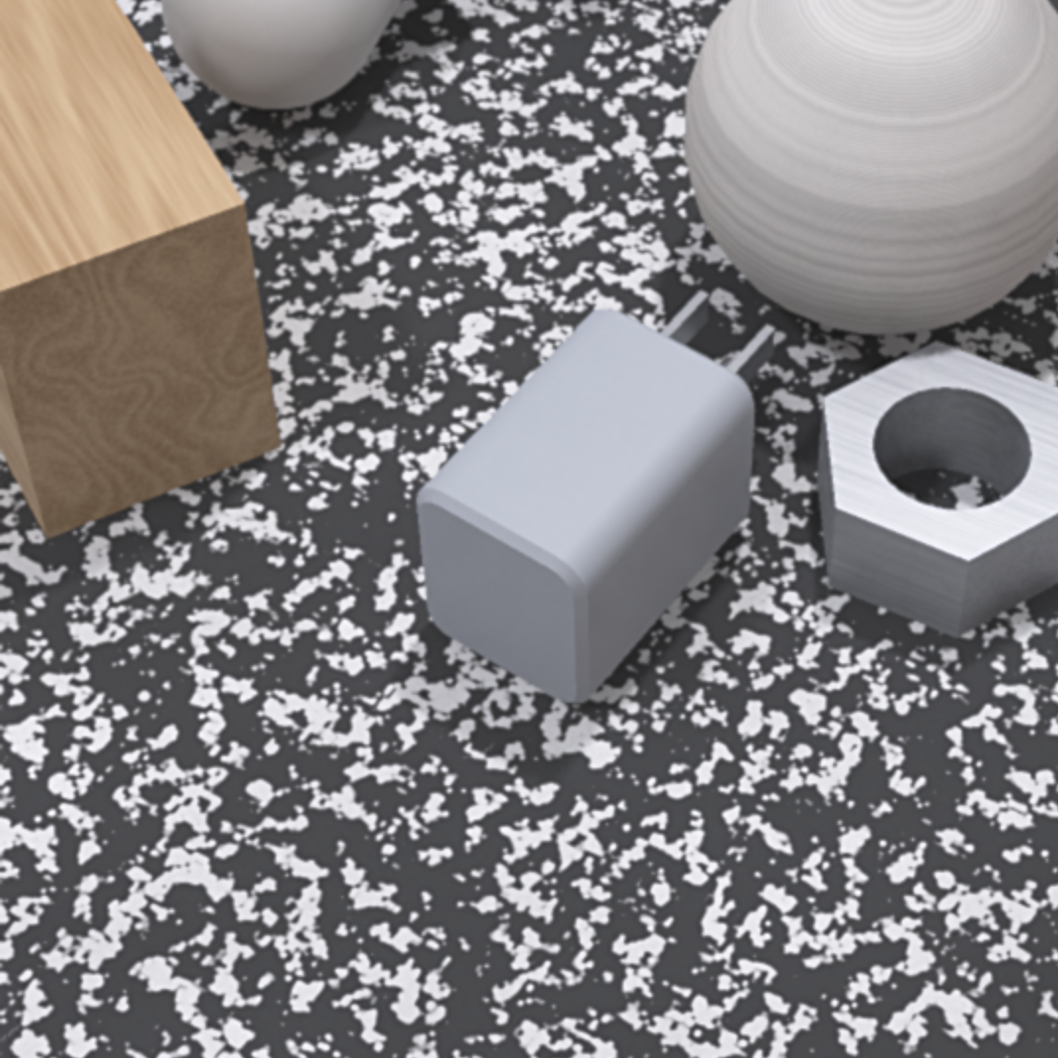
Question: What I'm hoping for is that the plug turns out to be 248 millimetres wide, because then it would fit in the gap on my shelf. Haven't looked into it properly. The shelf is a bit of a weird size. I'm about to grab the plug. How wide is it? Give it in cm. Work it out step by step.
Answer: Depth ≈ 43.8 cm
Edge pixels: (462, 642), (708, 359)
Span in the image = √((708 − 462)² + (642 − 359)²) = 375 px
Focal length ≈ 2860 px
True span = depth × span in the image / focal length = 43.8 × 375 / 2860 = 5.7 cm
